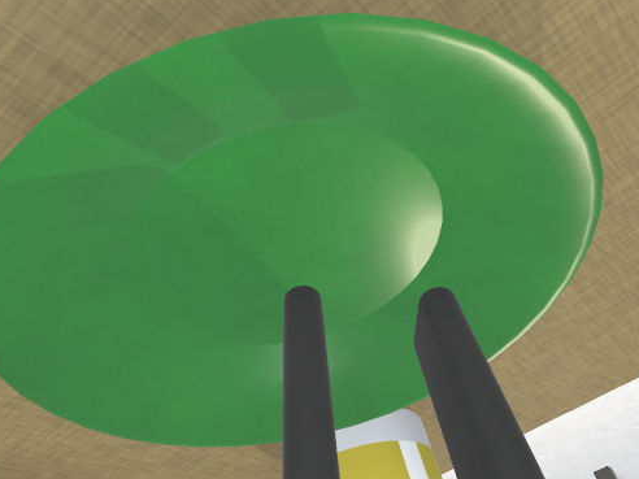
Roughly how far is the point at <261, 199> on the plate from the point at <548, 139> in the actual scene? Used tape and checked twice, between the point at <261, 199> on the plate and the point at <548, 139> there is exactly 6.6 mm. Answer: Roughly 6.6cm. The 6.6 mm figure must have the wrong number or unit.
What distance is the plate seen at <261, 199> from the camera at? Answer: 14.2cm
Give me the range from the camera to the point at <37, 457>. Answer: 21.9cm
